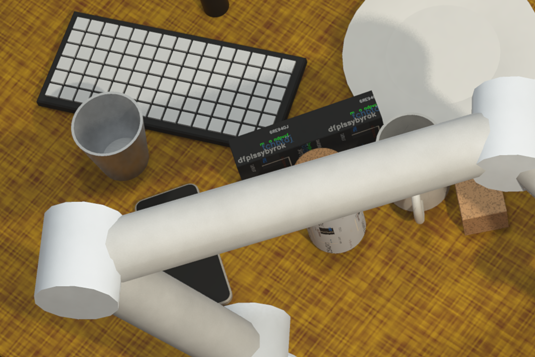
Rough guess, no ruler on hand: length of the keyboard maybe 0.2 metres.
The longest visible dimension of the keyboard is 0.3 metres.
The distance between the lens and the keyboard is 2.2 metres.
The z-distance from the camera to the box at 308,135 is 2.1 metres.
